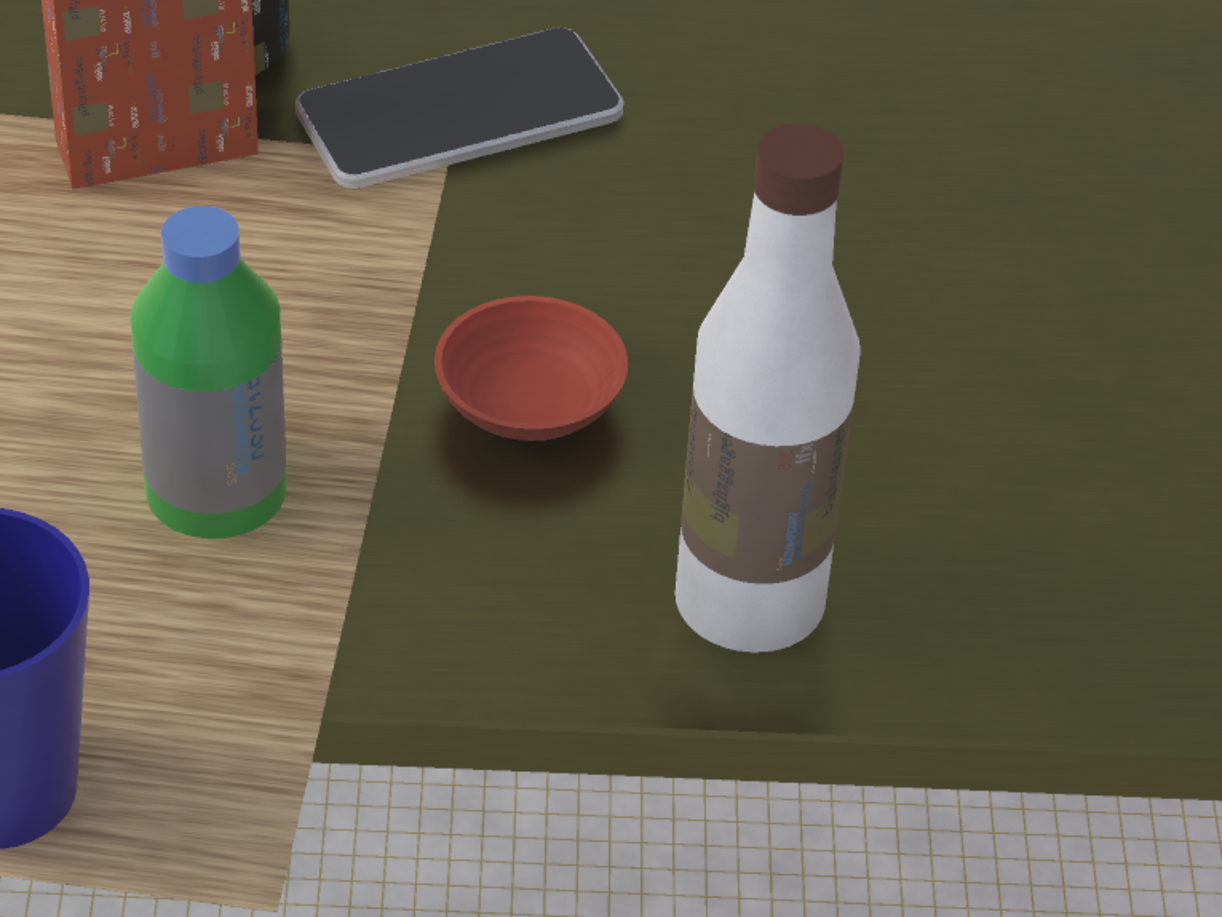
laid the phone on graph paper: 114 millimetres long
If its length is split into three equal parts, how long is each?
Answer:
38 millimetres
